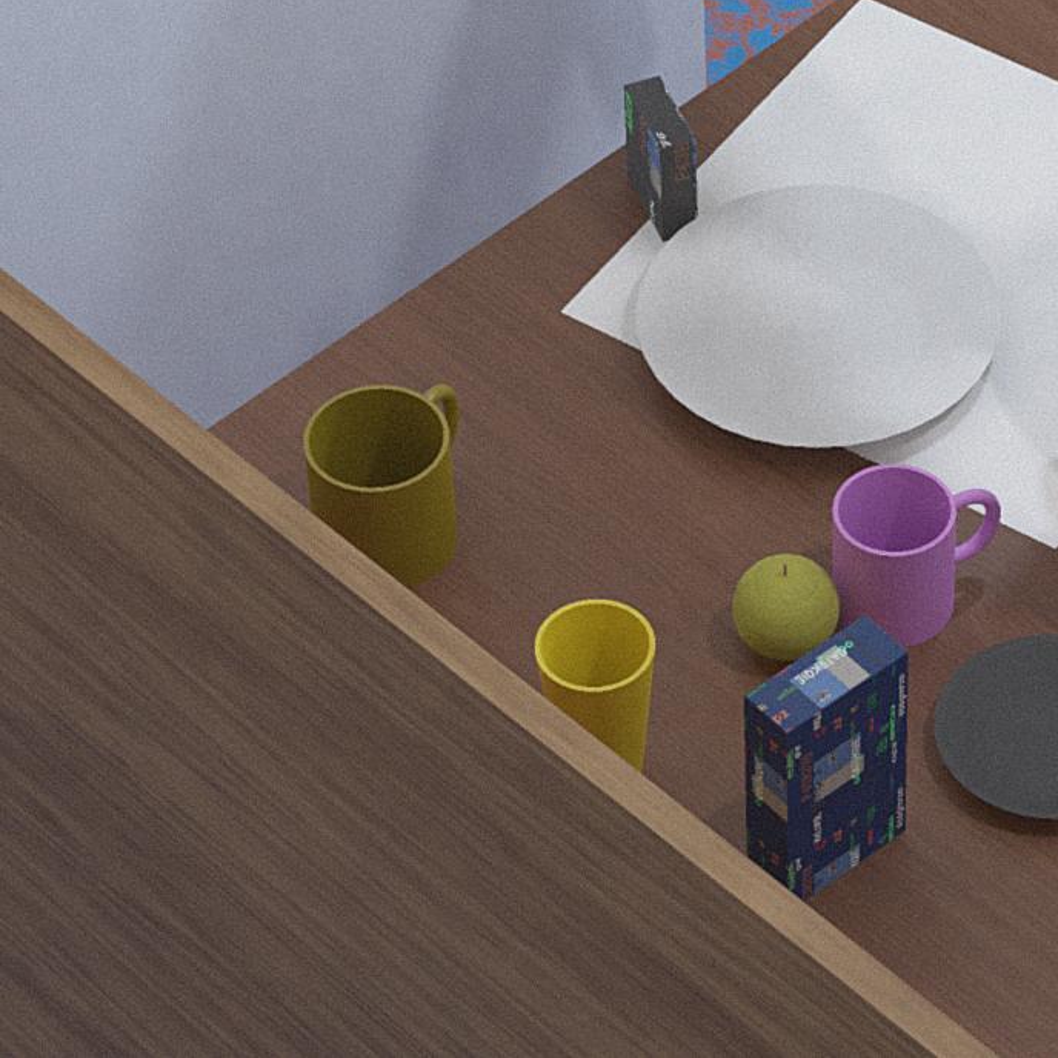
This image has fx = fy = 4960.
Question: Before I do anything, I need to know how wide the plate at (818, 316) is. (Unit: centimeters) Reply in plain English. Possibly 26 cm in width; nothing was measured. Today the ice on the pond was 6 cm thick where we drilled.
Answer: 24 cm wide.

